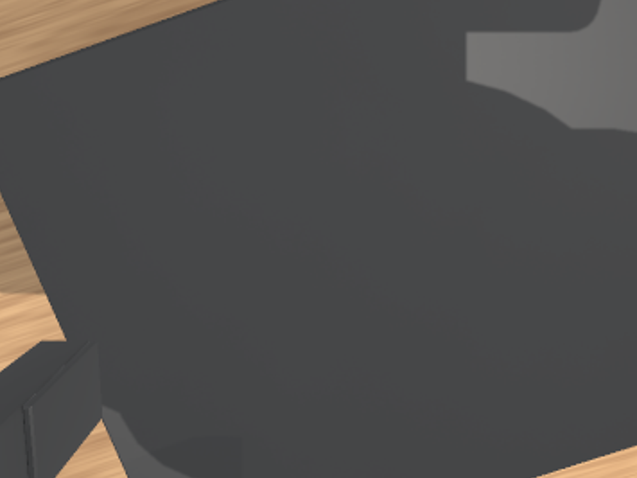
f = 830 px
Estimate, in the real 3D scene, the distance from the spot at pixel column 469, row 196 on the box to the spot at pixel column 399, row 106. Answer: 2.4 centimetres
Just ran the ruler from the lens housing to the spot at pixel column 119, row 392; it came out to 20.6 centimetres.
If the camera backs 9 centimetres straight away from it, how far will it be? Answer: 29.6 centimetres
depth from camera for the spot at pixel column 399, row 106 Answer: 18.3 centimetres
